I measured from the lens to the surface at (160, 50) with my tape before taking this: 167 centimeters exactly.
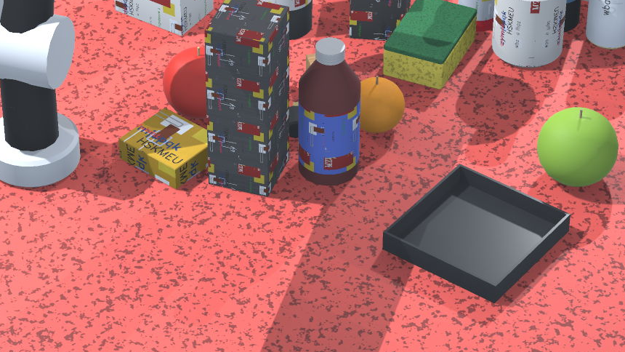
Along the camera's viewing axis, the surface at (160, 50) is 167 centimeters out.
